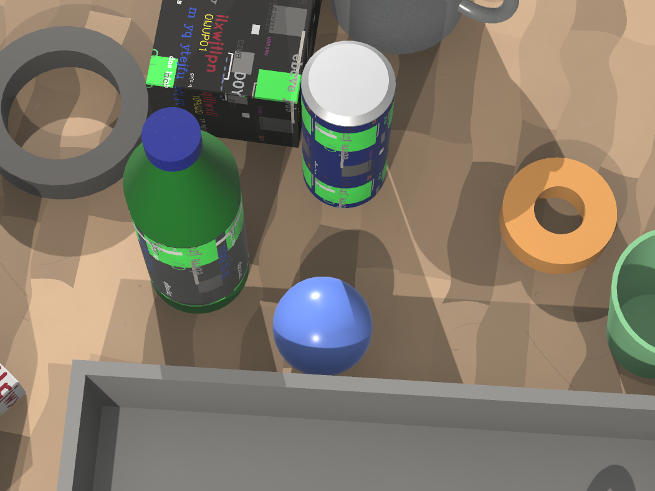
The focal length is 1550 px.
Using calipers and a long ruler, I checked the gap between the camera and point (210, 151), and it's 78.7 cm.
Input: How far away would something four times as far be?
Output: 314.8 cm
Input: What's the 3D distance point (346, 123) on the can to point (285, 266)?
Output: about 13.8 cm
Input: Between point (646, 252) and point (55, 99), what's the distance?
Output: about 37.9 cm
